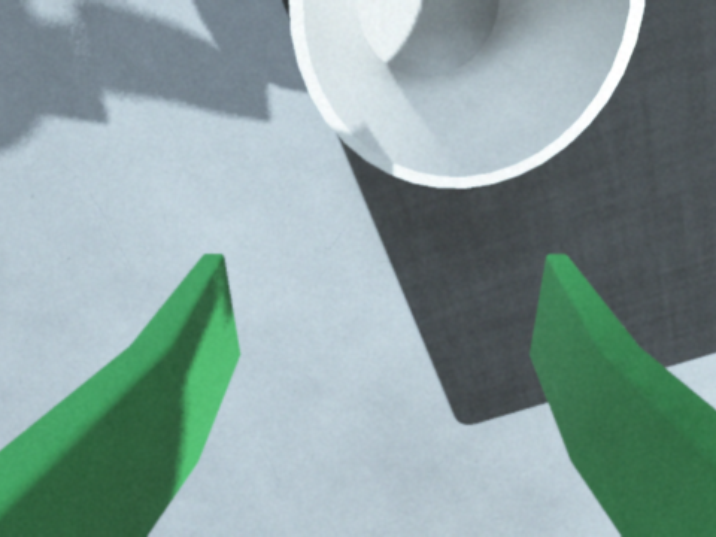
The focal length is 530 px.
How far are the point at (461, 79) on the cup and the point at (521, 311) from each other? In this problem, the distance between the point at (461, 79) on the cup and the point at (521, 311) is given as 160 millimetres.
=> Straight line: 160 millimetres.
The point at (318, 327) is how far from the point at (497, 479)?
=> 208 millimetres
